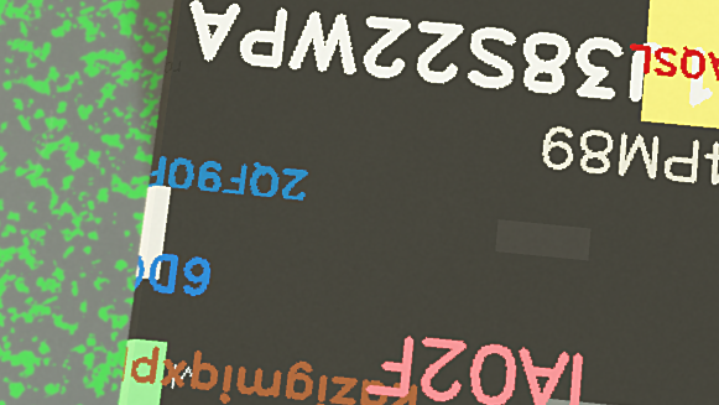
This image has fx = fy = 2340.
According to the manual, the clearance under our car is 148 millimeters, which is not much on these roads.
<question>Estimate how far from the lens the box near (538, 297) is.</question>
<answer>About 210 millimeters from the camera.</answer>
